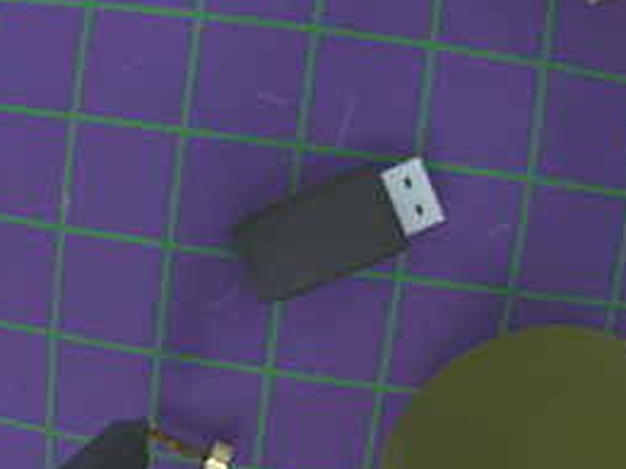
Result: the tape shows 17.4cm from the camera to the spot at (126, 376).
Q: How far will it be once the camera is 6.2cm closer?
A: 11.2cm.
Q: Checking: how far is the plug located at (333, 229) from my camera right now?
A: About 15.8cm.
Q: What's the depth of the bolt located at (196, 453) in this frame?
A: About 17cm.
